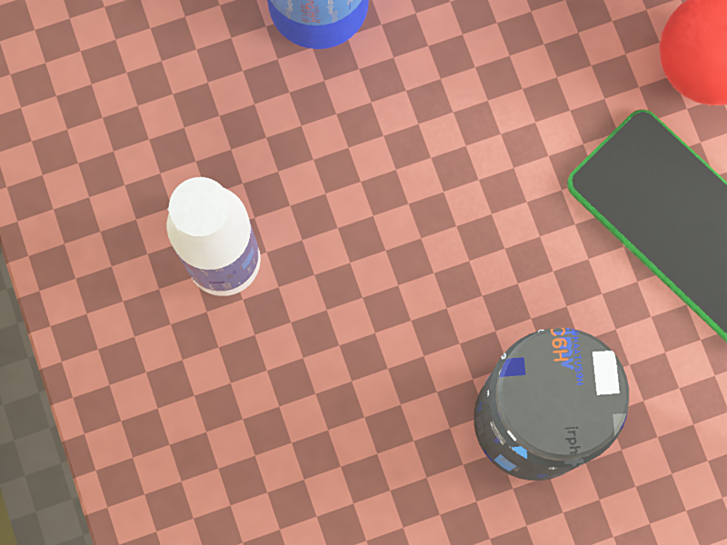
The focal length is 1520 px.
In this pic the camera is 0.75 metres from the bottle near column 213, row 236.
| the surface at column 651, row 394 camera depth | 0.86 metres |
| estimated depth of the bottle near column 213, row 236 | 0.75 metres |
